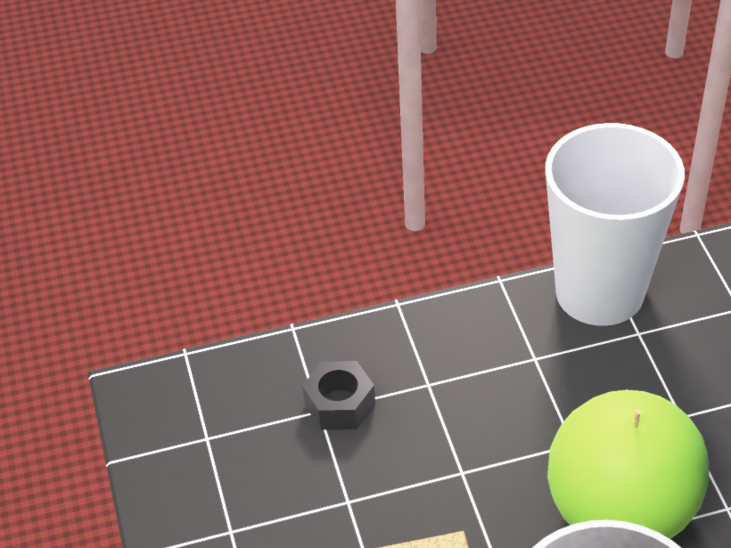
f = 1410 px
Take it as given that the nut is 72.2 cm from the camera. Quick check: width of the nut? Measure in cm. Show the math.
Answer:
Distance = 72.2 cm (from the question)
Endpoints: (303, 395), (373, 395)
Size in pixels = 373 - 303 = 70 px
True size = distance * size in pixels / focal length = 72.2 * 70 / 1410 = 3.6 cm
